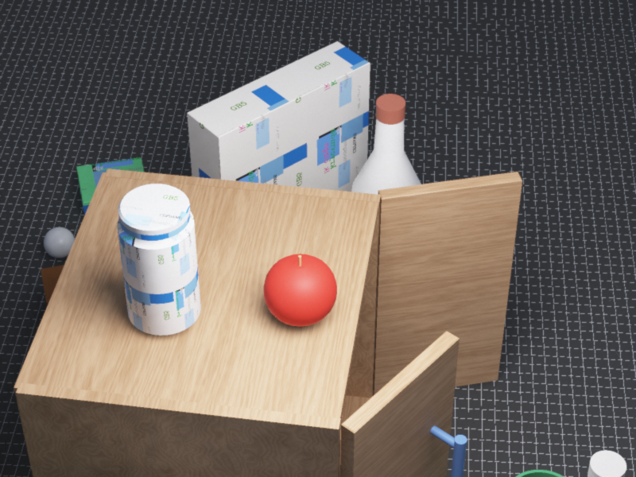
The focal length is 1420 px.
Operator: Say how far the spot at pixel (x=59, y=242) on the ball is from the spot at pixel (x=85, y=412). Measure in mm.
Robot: Somewhere around 551 millimeters.
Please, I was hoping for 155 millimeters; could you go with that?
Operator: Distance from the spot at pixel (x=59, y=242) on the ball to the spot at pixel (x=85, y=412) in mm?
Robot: Somewhere around 551 millimeters.
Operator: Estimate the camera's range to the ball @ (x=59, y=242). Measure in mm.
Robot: It's roughly 1694 millimeters from the lens.
